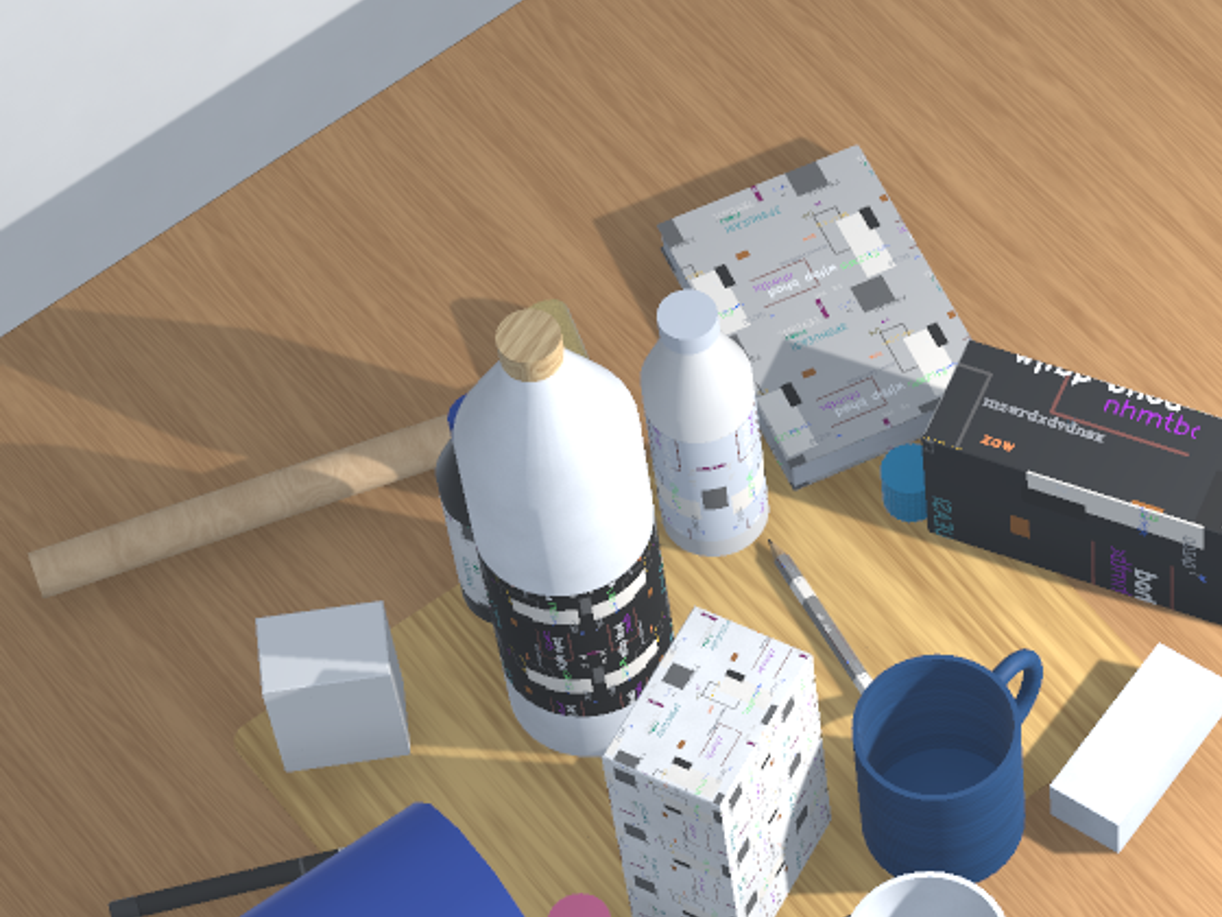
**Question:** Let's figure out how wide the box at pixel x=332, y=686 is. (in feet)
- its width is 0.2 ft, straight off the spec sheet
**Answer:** 0.2 ft

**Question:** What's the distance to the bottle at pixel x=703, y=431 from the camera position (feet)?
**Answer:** approx. 7.3 ft

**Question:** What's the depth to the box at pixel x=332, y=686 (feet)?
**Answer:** approx. 7.3 ft

